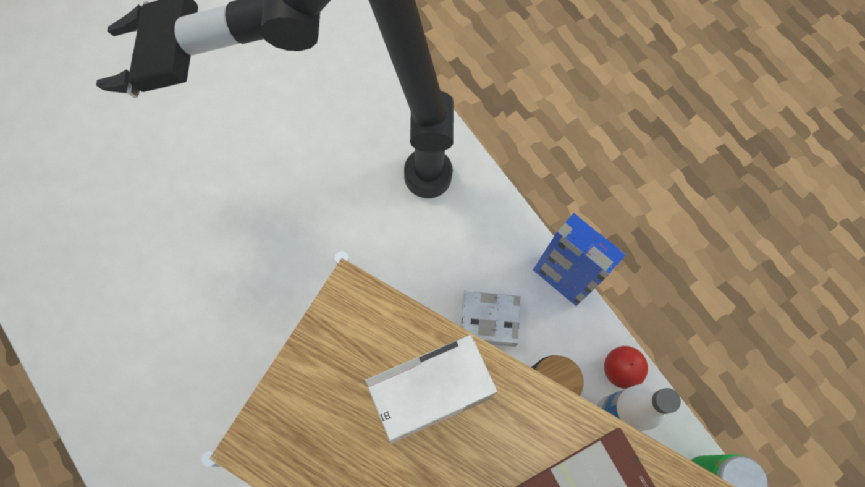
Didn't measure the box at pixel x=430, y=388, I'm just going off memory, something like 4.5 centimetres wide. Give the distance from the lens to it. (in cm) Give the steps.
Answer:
Actual size ≈ 6.2 cm
Opposite edges: (418, 357), (444, 419)
Size in the image = sqrt((444 - 418)^2 + (419 - 357)^2) = 67 px
Focal length ≈ 690 px
Depth = focal length * actual size / size in the image = 690 * 6.2 / 67 = 63.9 cm
